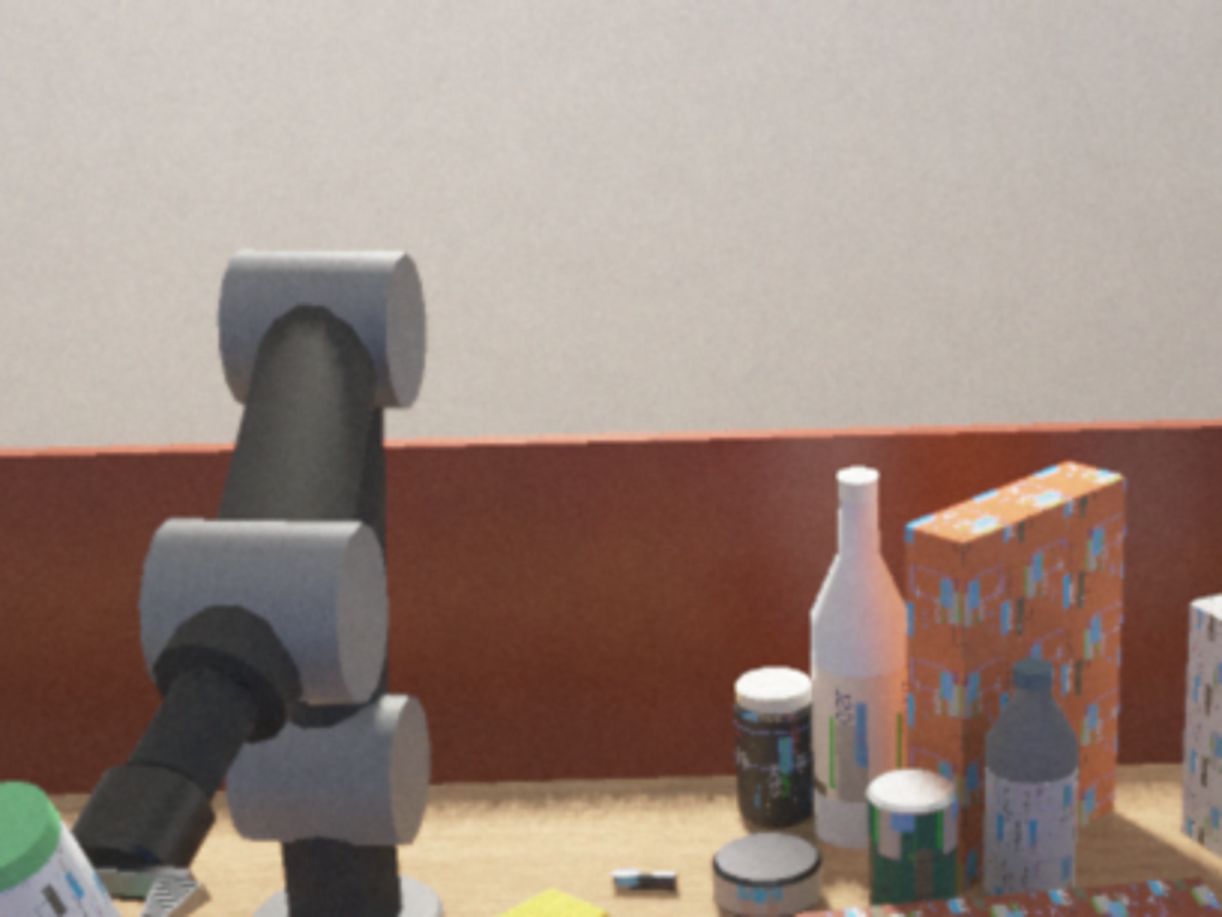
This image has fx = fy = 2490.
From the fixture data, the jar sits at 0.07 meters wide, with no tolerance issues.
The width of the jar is 0.07 meters.
